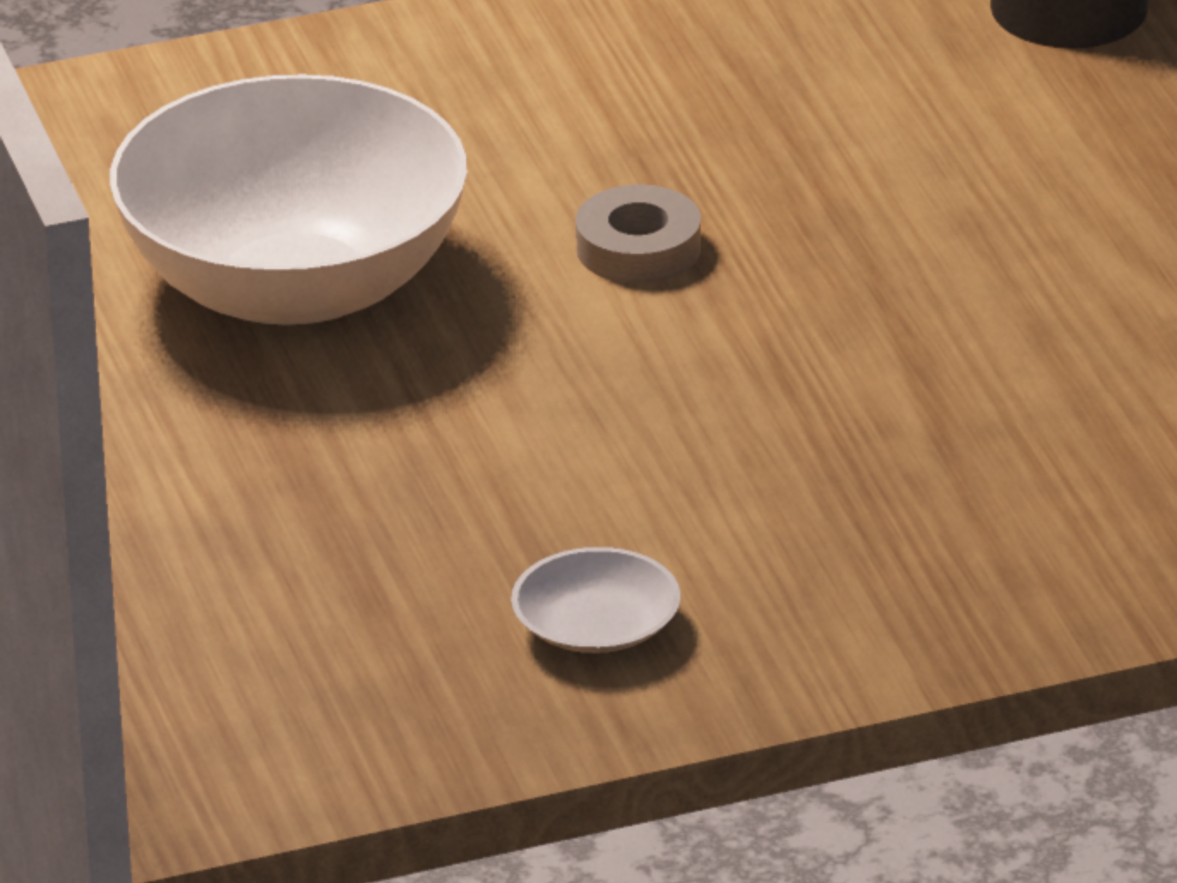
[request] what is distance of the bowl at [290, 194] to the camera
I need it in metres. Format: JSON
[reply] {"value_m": 4.29}
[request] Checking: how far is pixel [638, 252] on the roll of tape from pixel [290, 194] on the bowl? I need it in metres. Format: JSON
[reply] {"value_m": 0.2}
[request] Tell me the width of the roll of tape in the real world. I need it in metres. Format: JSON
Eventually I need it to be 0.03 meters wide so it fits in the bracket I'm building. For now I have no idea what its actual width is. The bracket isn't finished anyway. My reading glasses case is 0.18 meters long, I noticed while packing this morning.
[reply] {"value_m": 0.06}
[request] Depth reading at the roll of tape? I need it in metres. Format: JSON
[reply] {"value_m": 4.24}
